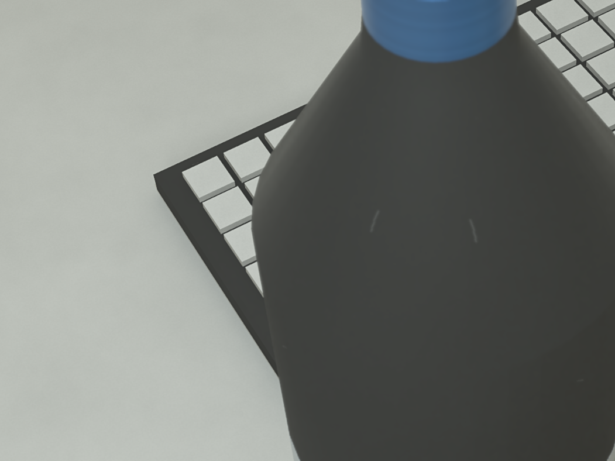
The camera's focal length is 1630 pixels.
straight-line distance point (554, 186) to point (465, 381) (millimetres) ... 45
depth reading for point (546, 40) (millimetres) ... 696
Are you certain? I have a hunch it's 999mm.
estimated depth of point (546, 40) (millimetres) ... 696
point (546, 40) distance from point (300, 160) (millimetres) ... 371
